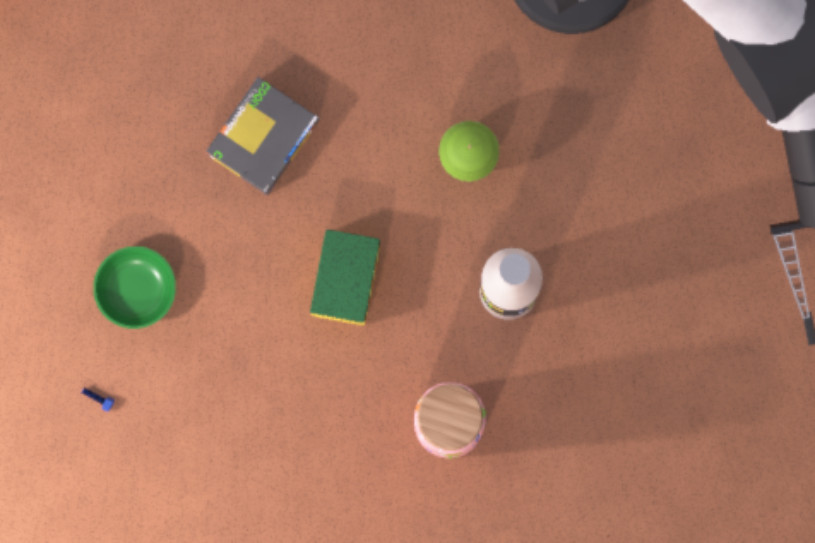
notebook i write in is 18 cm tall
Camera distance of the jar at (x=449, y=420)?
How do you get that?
Actual size ≈ 6.9 cm
Endpoints: (415, 419), (485, 419)
Size in pixels = 485 - 415 = 70 px
Focal length ≈ 3450 px
Depth = focal length × actual size / size in pixels = 3450 × 6.9 / 70 = 340.1 cm
